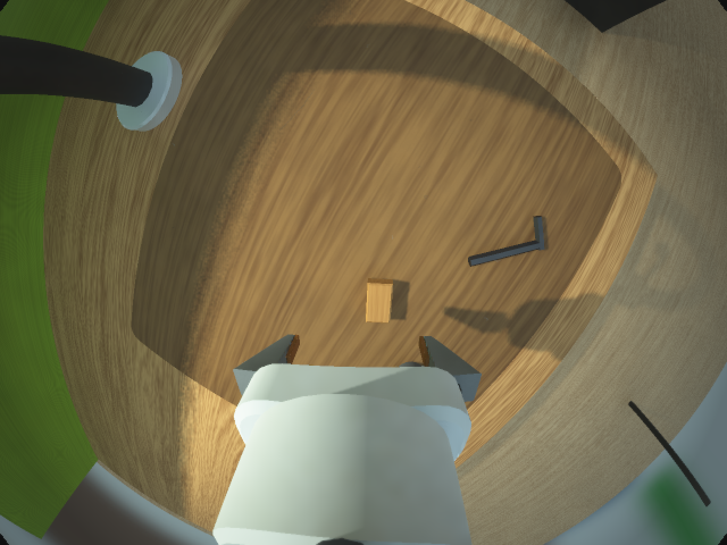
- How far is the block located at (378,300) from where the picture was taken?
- About 23.8 centimetres
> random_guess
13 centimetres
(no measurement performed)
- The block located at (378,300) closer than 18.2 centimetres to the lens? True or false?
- False
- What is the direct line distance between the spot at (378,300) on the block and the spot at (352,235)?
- About 6 centimetres
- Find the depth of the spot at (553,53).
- About 62.2 centimetres
